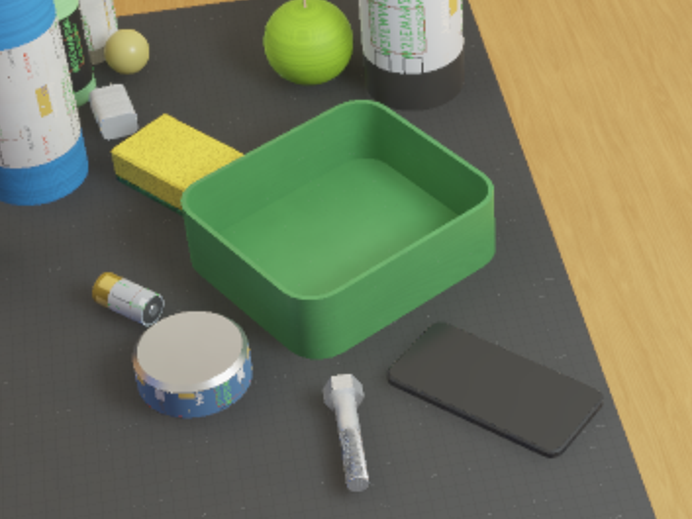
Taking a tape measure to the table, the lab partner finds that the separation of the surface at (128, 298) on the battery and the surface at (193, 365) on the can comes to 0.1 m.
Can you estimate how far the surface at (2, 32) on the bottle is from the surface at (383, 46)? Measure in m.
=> 0.31 m.
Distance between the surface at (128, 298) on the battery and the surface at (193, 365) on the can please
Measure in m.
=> 0.1 m.
